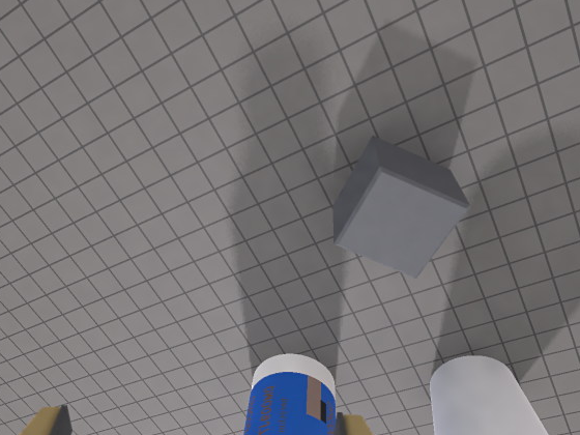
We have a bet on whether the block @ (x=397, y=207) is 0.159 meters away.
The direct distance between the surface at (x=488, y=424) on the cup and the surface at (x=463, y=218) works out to 0.1 meters.
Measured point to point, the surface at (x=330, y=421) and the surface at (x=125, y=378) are 0.143 meters apart.
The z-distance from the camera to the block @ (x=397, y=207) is 0.206 meters.
